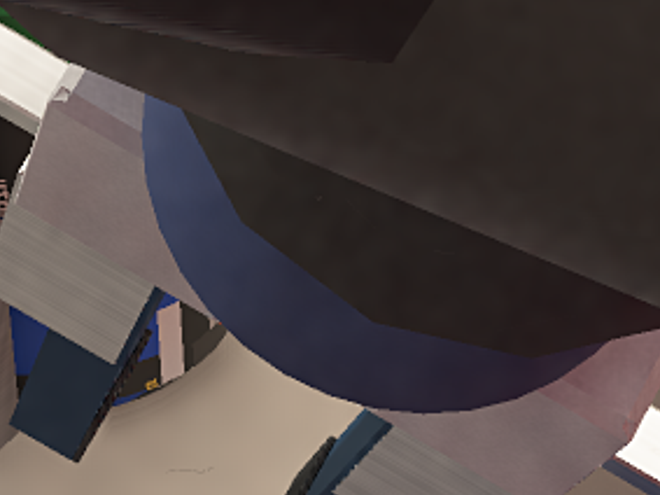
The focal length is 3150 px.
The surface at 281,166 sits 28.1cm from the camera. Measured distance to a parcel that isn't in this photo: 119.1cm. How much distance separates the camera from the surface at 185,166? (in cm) 32.3cm.
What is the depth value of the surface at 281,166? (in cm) Using the given value, 28.1cm.
